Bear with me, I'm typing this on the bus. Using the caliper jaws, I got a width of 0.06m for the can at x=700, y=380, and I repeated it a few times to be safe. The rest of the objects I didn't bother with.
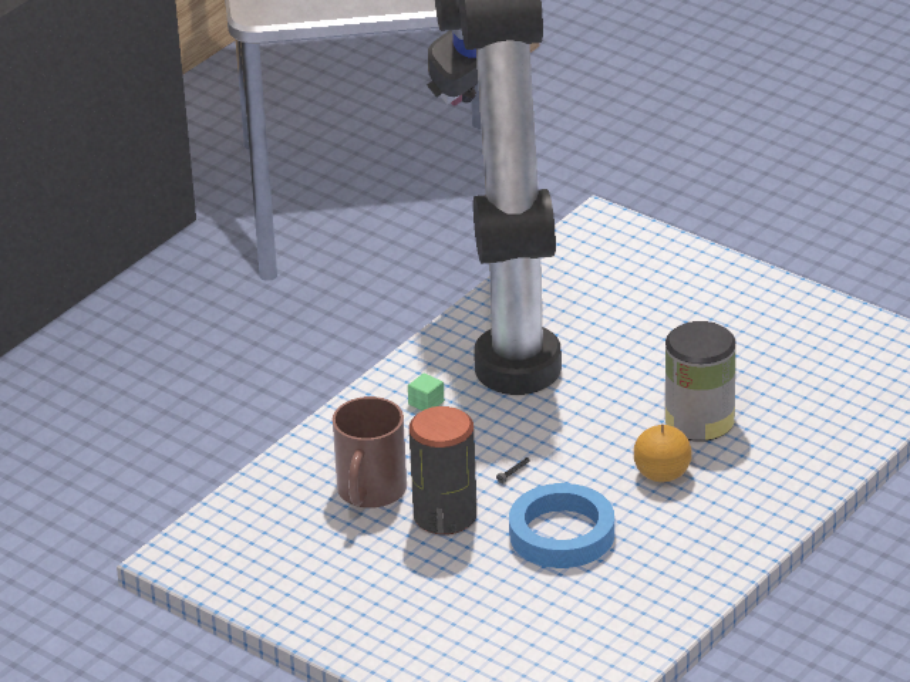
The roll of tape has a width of 0.09m.
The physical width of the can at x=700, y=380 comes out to 0.06m.
